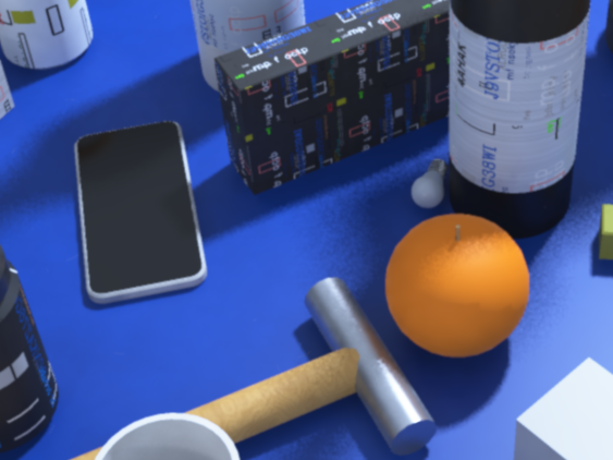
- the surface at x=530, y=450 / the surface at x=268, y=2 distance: 13.9 inches
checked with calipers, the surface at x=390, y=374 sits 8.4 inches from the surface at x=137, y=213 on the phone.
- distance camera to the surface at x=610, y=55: 34.6 inches
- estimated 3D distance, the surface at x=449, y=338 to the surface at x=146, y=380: 6.8 inches
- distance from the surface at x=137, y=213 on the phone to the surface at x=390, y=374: 8.4 inches
